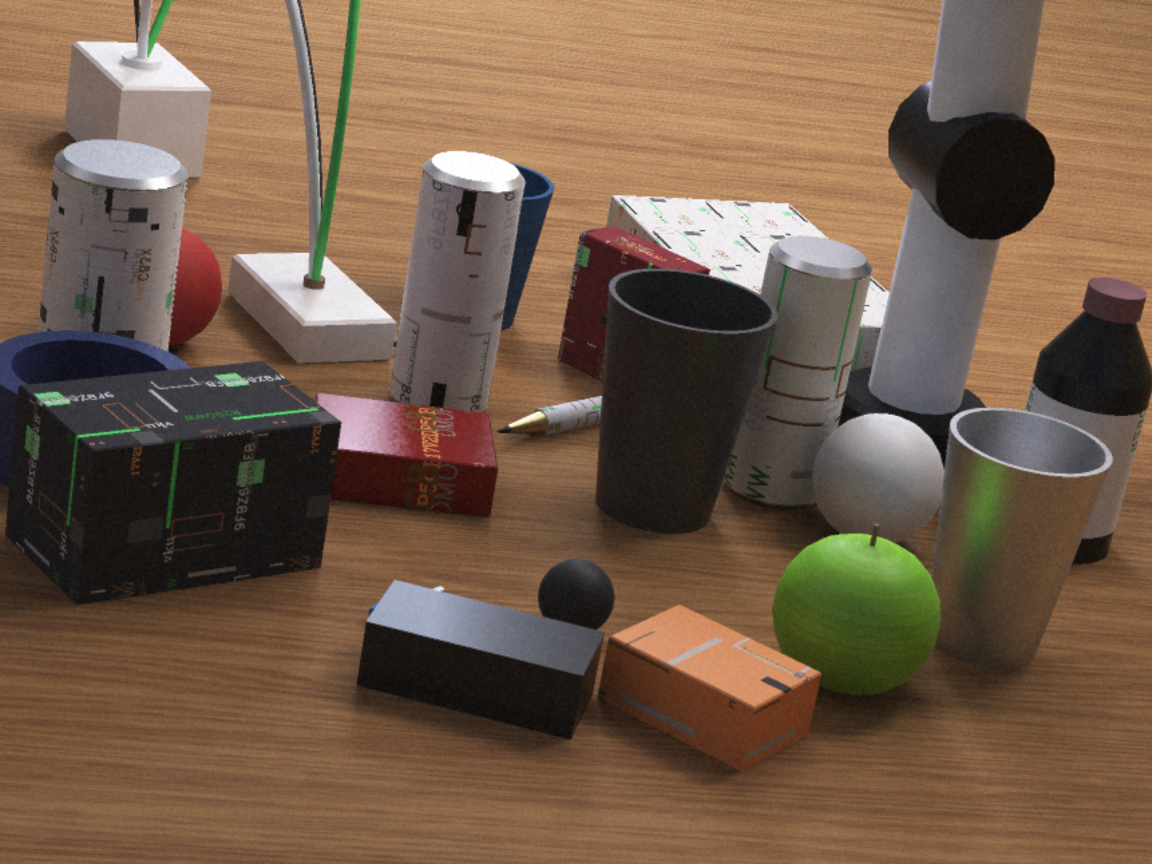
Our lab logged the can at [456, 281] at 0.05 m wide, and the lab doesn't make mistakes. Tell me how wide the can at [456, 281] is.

0.05 m.

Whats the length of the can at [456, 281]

About 0.13 m.

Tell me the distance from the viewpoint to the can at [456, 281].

About 1.41 m.

